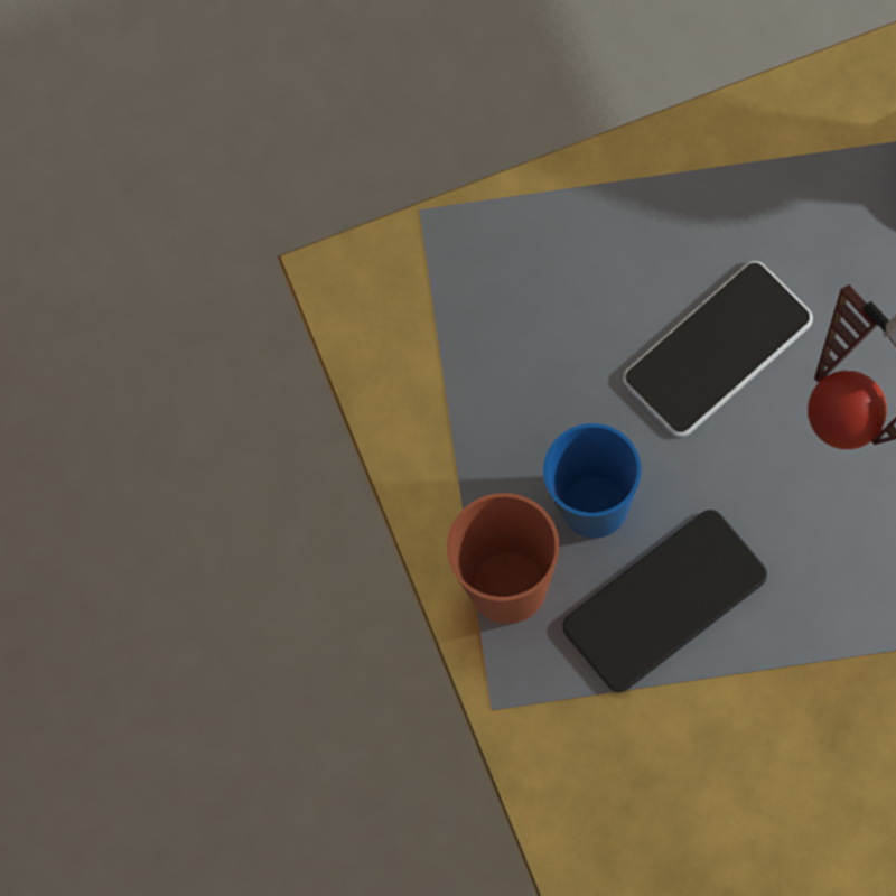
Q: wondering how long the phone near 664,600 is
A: 0.15 metres
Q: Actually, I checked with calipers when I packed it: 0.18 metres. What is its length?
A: 0.18 metres
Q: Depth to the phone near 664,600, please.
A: 4.24 metres
